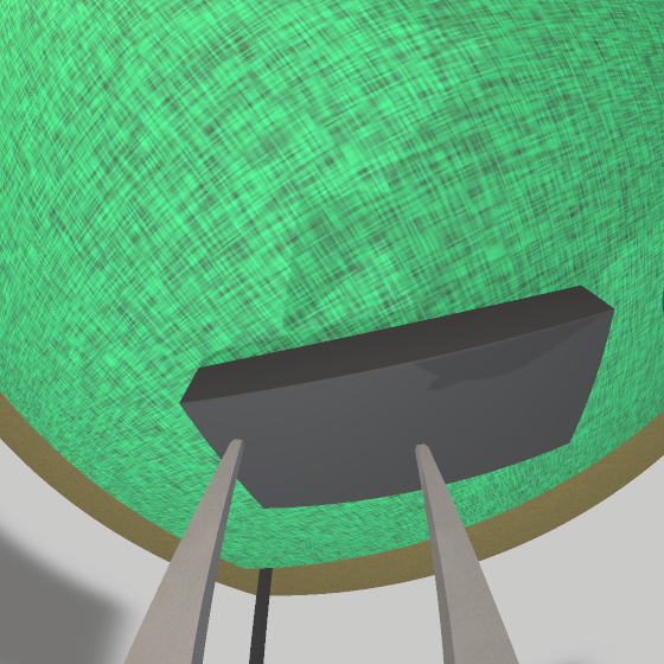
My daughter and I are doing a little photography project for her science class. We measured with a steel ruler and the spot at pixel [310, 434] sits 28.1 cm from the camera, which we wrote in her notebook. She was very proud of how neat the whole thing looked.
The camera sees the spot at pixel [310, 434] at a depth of 28.1 cm.
